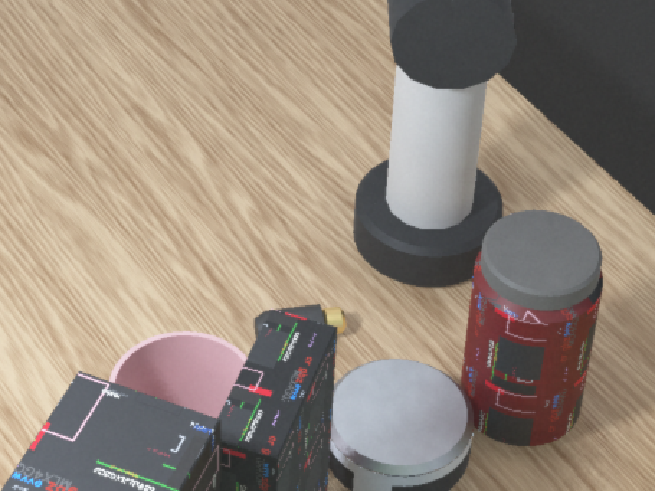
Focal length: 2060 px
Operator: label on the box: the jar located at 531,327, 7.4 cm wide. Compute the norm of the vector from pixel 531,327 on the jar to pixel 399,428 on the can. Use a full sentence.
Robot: From pixel 531,327 on the jar to pixel 399,428 on the can it is 10.5 cm.
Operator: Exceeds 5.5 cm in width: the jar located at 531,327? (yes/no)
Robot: yes
